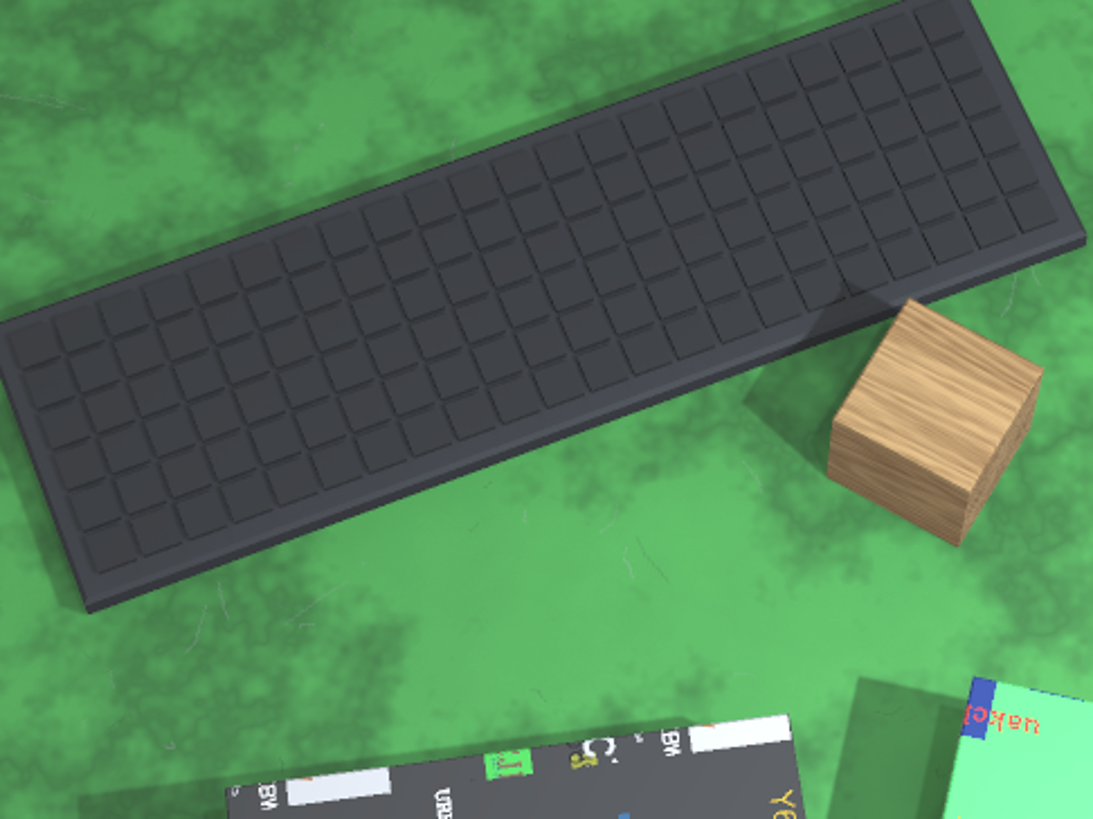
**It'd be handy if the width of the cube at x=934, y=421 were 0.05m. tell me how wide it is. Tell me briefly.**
Maybe 0.07m.

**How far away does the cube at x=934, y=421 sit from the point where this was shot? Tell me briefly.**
I'd say 1.43m.

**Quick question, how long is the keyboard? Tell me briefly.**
0.43m or so.

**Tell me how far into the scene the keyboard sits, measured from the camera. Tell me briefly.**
The keyboard sits about 1.5m away.

